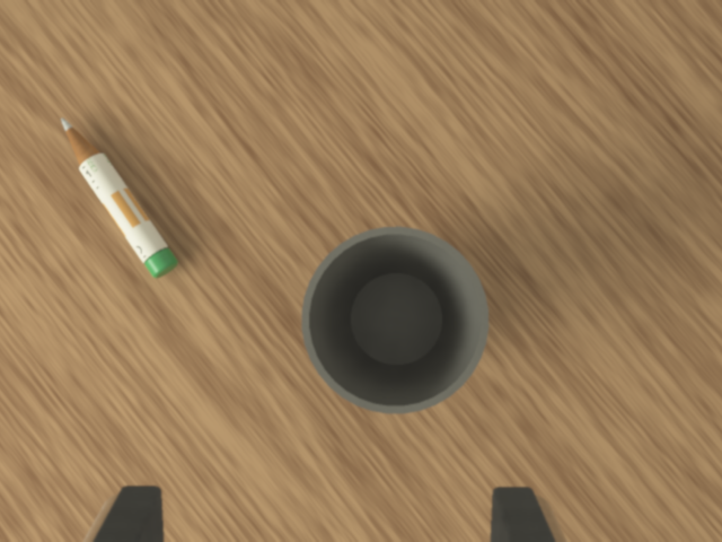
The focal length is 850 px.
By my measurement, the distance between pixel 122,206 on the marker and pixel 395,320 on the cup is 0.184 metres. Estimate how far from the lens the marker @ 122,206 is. Around 0.529 metres
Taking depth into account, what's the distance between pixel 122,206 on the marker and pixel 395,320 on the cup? 0.184 metres
